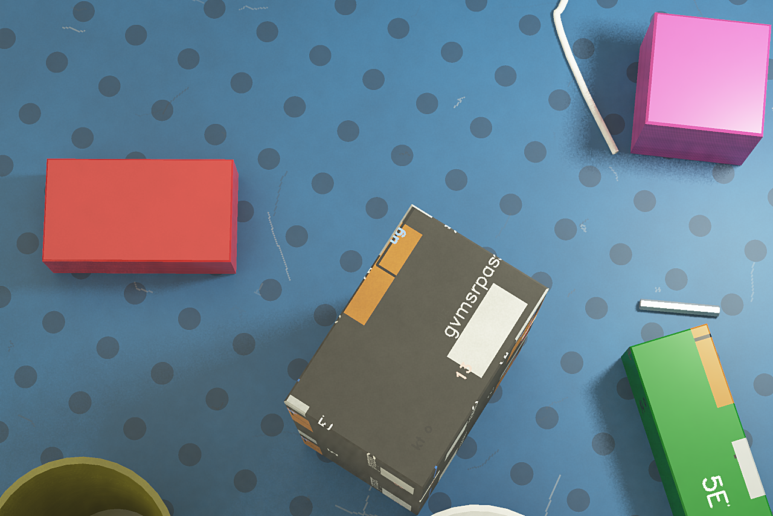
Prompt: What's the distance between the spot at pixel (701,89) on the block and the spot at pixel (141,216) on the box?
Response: ~11 in.

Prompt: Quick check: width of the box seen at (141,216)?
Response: ~2 in.

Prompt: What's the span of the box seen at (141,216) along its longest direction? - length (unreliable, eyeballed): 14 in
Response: ~4 in.

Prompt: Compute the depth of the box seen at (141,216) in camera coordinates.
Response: ~34 in.

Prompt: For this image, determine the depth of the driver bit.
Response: ~35 in.

